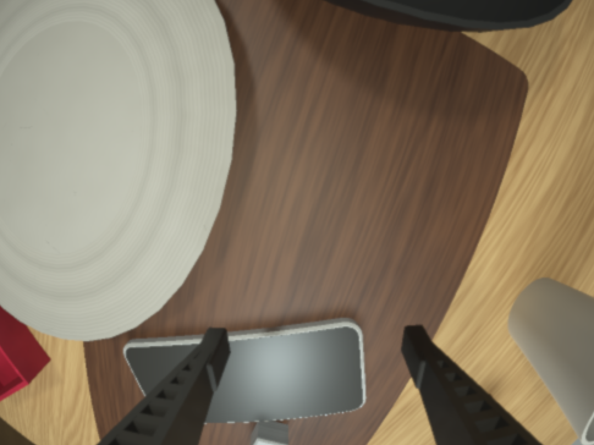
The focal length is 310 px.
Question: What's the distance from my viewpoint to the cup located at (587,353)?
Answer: Roughly 9.8 centimeters.

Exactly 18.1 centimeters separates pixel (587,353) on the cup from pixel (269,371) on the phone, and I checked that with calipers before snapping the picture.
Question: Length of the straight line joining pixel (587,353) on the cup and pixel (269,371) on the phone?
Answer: According to the information above, 18.1 centimeters.

